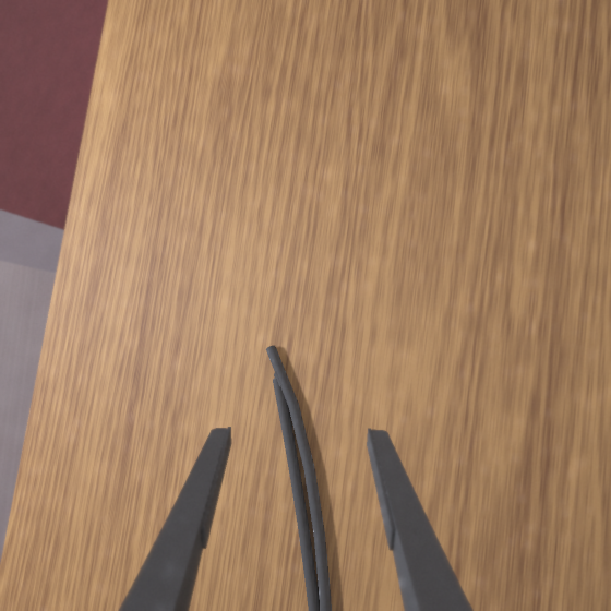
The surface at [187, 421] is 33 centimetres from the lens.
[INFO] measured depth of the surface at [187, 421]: 33 centimetres
